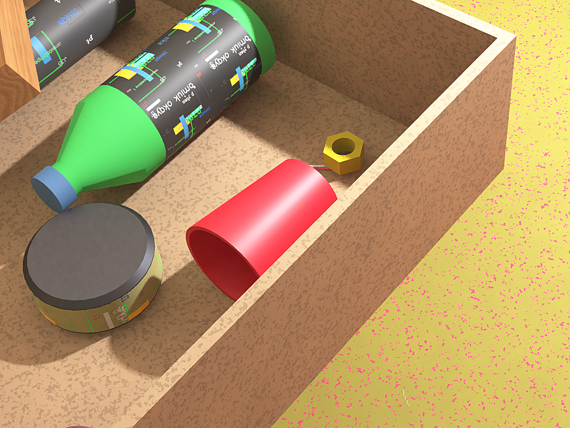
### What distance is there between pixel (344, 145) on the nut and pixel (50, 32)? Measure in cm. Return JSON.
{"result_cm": 24}

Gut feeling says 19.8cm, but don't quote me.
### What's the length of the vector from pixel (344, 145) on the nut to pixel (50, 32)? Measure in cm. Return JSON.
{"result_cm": 24}

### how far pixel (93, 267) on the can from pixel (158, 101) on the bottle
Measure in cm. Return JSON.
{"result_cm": 12.2}

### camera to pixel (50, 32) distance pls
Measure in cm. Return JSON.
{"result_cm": 77.2}

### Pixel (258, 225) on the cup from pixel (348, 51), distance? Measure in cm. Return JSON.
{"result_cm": 17.7}

